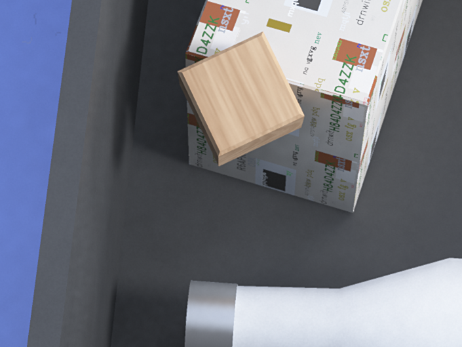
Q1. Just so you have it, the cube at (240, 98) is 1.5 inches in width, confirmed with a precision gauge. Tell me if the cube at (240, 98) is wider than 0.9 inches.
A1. yes

